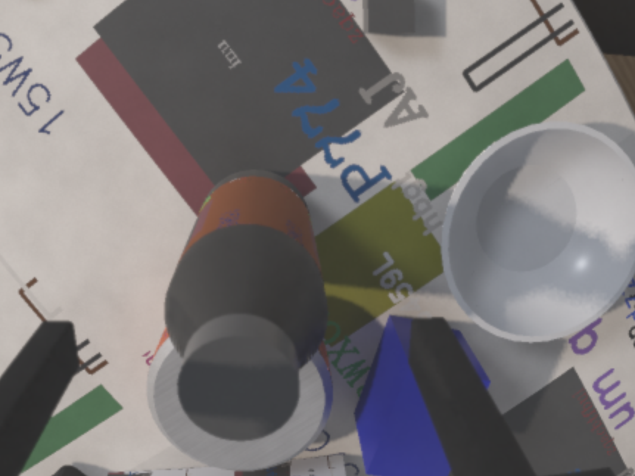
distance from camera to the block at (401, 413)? approximately 268mm
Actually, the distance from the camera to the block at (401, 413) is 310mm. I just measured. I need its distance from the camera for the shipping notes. 310mm
